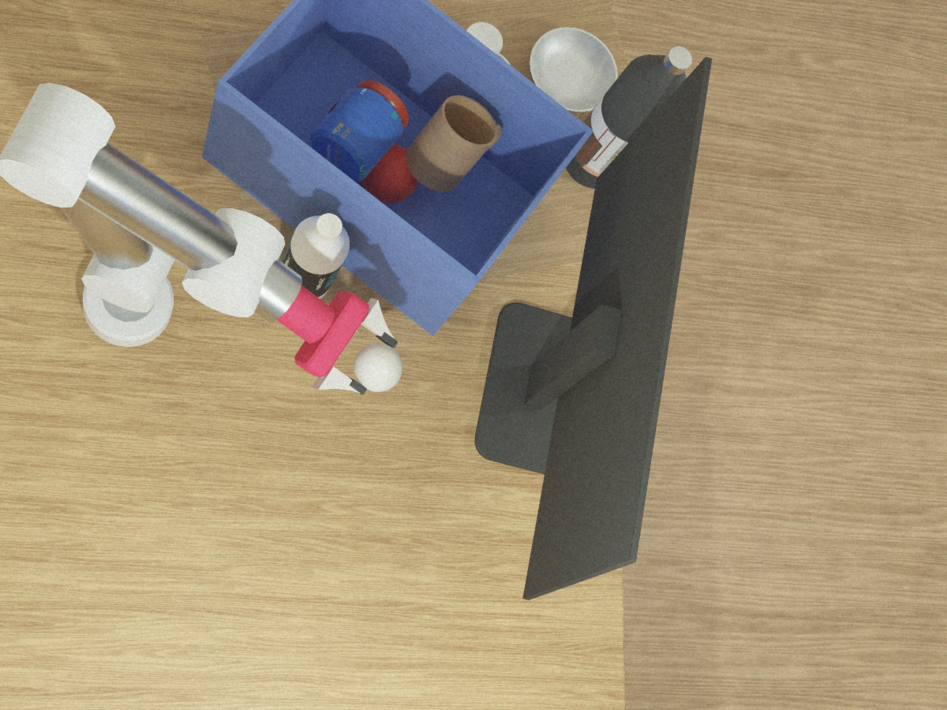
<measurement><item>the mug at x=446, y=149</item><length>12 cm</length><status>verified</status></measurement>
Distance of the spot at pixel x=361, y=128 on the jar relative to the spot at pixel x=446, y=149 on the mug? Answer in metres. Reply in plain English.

From the spot at pixel x=446, y=149 on the mug to the spot at pixel x=361, y=128 on the jar it is 0.11 m.

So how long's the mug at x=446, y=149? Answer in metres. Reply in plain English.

The true length of the mug at x=446, y=149, not its pixel size, is 0.12 m.

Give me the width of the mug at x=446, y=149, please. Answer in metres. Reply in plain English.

The true width of the mug at x=446, y=149 is 0.08 m.

